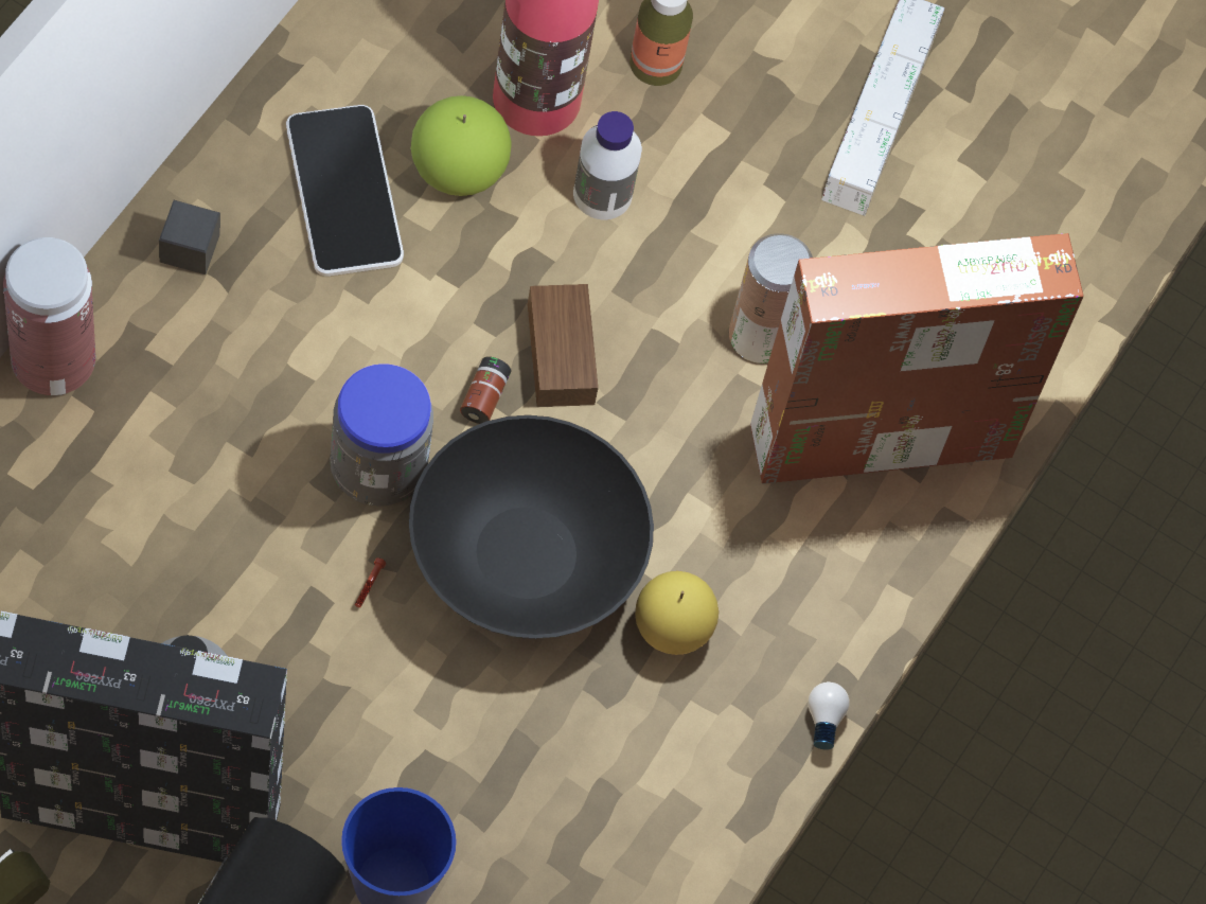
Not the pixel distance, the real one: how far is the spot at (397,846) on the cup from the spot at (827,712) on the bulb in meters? around 0.35 m
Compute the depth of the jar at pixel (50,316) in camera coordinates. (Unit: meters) around 2.94 m
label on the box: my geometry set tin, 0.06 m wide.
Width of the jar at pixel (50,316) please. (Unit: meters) around 0.07 m
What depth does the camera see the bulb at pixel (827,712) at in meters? around 2.96 m
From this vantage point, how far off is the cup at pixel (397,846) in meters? around 2.91 m
